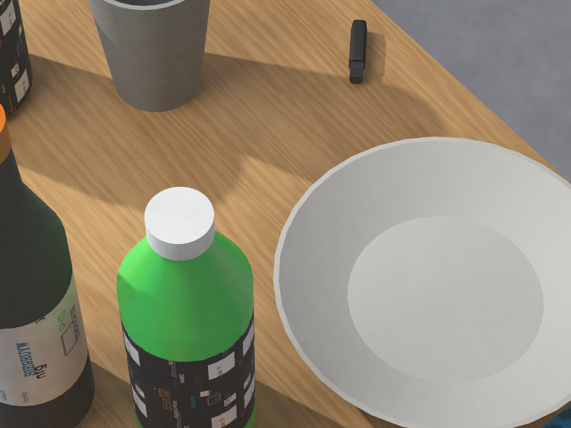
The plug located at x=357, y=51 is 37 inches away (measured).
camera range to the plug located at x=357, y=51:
37 inches
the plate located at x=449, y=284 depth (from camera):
33.6 inches
